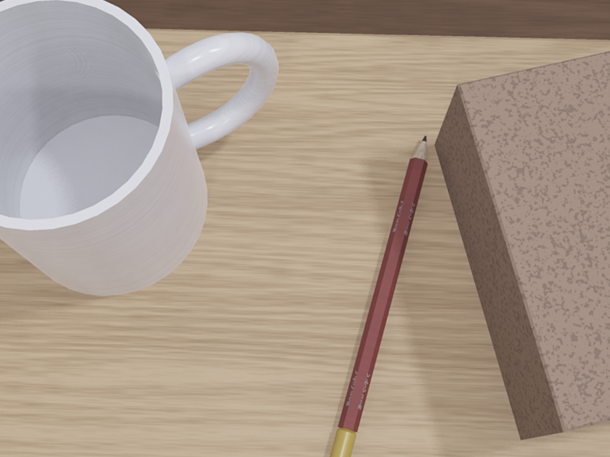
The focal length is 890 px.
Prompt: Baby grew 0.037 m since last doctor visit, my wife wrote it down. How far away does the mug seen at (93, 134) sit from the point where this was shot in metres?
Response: 0.345

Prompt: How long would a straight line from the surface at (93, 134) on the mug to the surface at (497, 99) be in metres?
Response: 0.155

